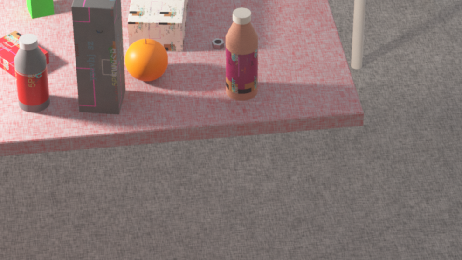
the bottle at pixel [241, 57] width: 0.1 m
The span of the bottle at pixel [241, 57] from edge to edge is 0.1 m.
